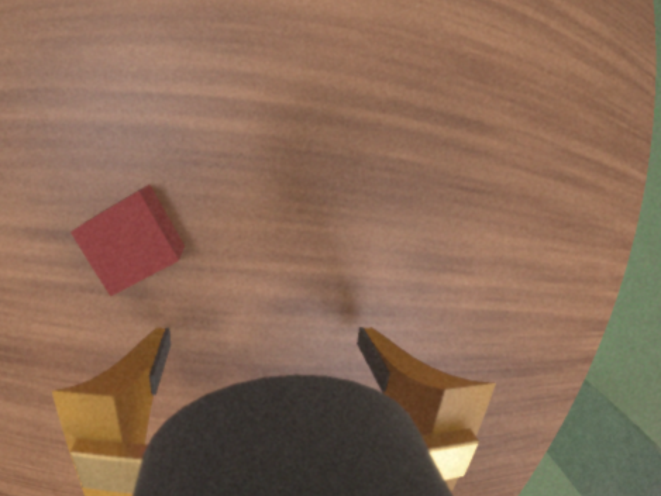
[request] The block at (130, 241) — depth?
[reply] approx. 11.1 centimetres
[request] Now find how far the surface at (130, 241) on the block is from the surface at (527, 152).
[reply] approx. 15.5 centimetres
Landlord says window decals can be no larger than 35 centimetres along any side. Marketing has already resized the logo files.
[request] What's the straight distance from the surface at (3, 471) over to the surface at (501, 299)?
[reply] approx. 26.9 centimetres
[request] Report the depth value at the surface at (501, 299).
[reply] approx. 17.1 centimetres
